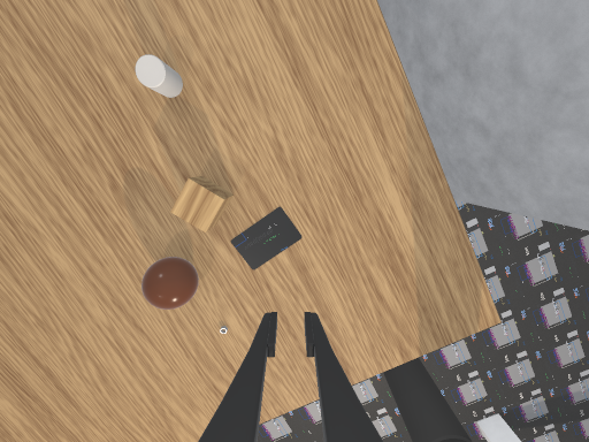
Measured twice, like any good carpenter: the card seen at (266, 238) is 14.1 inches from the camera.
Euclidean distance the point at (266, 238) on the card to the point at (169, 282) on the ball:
5.1 inches.
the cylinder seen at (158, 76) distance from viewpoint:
10.8 inches.
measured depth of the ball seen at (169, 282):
12.1 inches.
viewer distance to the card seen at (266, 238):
14.1 inches.
